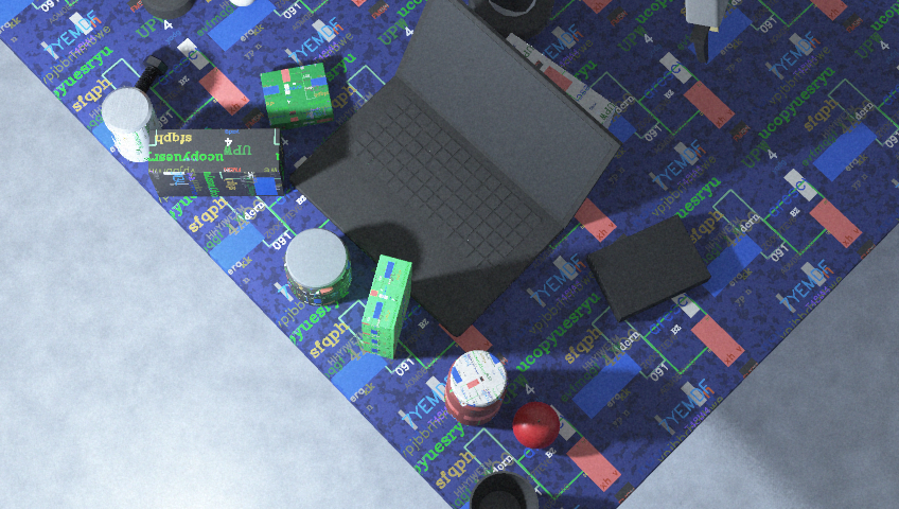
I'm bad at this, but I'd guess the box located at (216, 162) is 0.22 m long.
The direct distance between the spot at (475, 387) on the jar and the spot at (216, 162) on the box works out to 0.46 m.
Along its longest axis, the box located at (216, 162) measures 0.18 m.
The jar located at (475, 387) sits 1.92 m from the camera.
